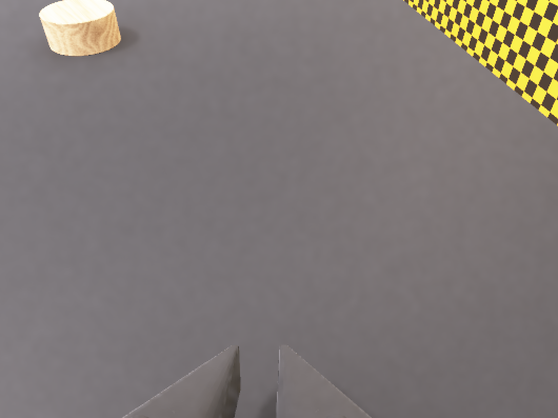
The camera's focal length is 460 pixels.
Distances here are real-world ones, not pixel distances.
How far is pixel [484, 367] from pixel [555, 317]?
About 0.038 m
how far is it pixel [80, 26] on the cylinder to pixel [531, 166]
About 0.293 m
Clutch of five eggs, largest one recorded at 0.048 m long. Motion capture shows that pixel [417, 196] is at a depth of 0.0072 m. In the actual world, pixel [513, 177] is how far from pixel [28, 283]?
About 0.224 m
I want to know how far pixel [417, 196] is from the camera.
About 0.216 m, going by the photo. Is 0.0072 m a typo?
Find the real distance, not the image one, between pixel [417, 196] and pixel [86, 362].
About 0.156 m
